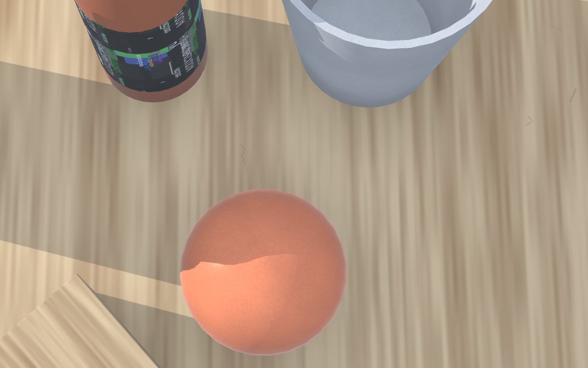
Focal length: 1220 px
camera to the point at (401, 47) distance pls 429 mm
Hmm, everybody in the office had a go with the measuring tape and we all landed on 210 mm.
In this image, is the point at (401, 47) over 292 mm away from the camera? No
